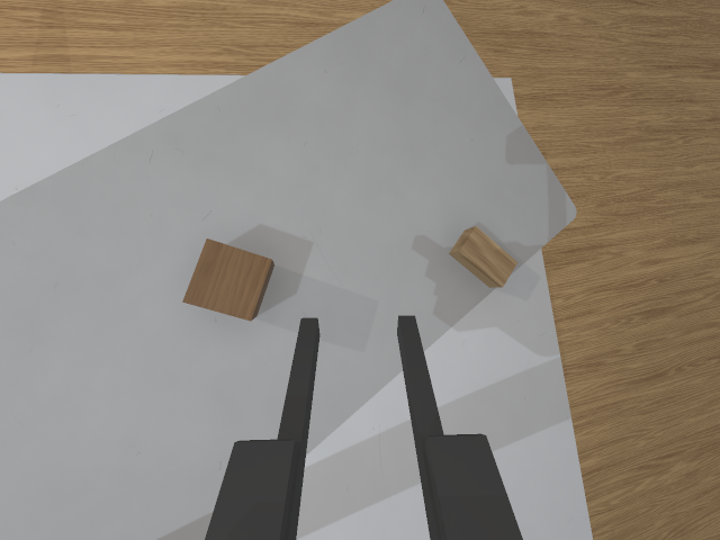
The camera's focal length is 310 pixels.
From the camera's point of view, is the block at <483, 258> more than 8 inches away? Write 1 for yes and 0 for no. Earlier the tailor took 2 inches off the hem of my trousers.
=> 1
